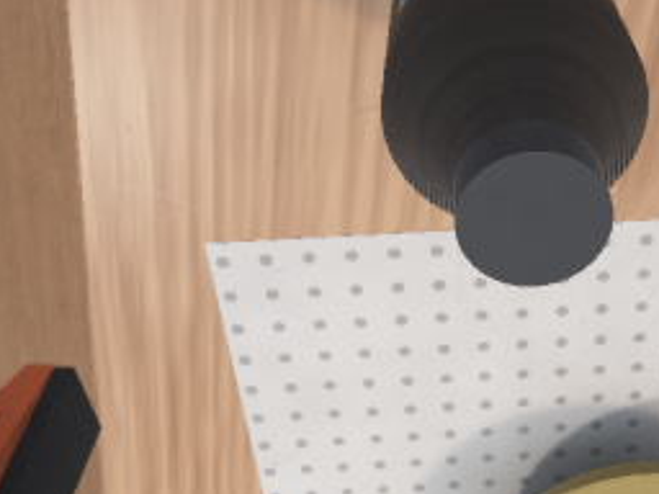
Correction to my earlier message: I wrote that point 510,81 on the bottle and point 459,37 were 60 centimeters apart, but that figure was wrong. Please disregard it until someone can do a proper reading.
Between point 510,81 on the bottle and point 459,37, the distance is 1.7 centimeters.
